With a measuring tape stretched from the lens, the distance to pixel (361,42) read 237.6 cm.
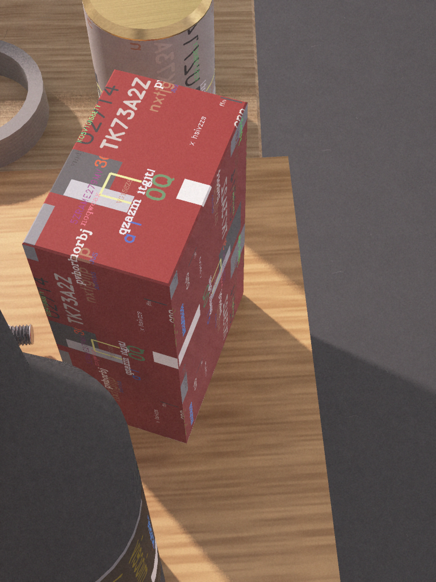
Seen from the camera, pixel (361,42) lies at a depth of 237.6 cm.
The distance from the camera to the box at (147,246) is 48 cm.
